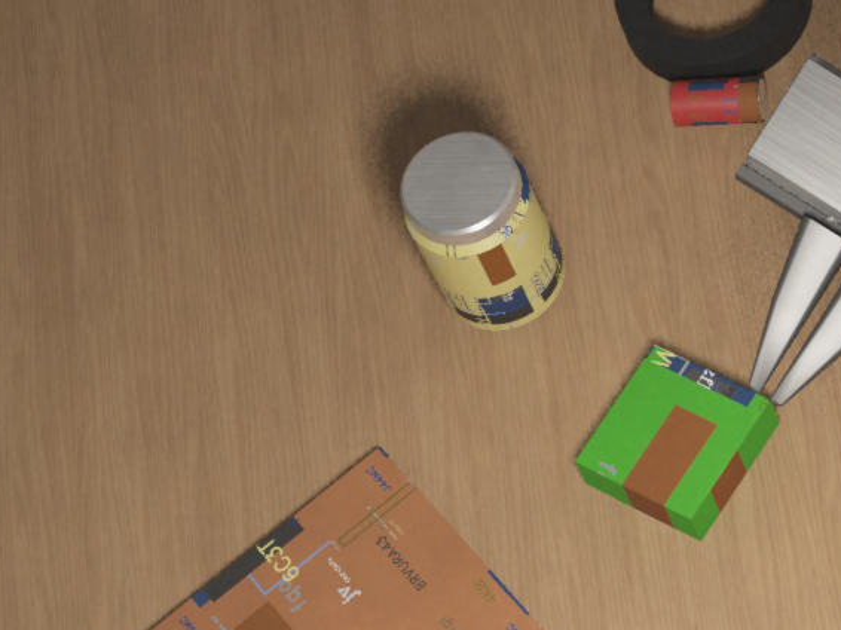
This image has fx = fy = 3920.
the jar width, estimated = 0.07 m
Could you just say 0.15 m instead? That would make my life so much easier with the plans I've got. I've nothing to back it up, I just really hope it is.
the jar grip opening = 0.07 m
